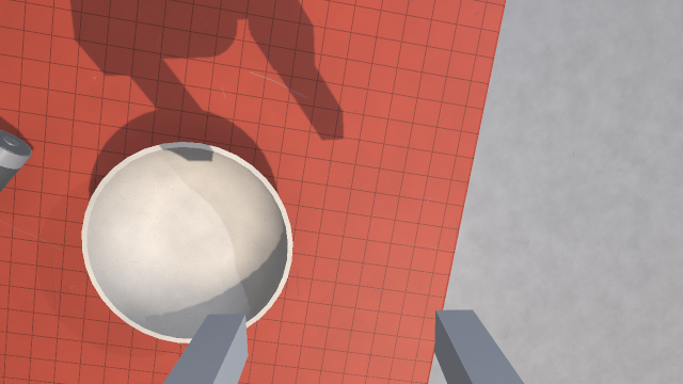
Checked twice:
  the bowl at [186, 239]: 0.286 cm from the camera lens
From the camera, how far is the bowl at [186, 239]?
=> Roughly 0.286 m. The 0.286 cm figure must have the wrong number or unit.
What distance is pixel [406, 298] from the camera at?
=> 0.304 m, roughly.
